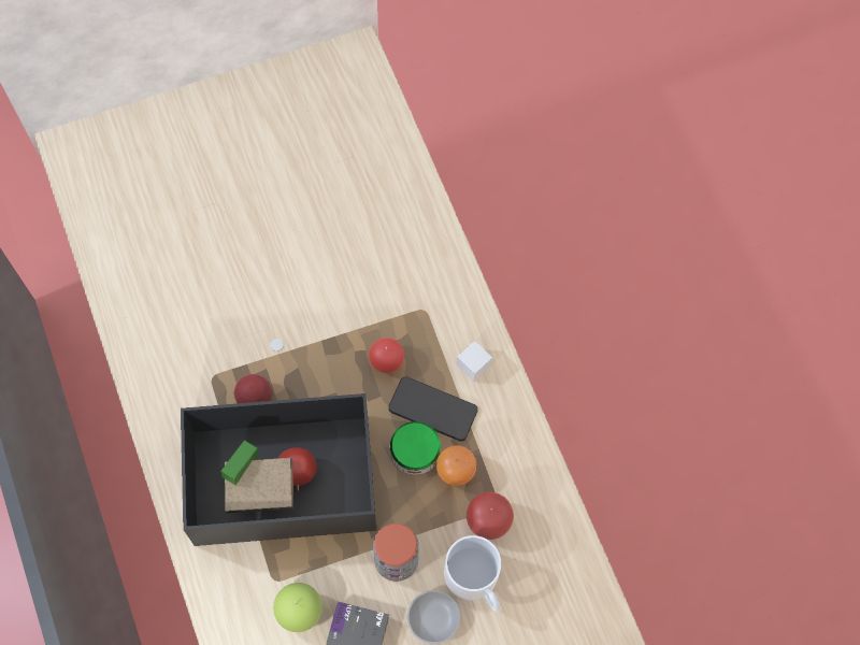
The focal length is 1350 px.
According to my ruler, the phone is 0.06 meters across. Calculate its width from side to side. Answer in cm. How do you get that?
Physical size ≈ 6.0 cm (your figure)
No estimate is needed, so the answer is 6.0 cm.
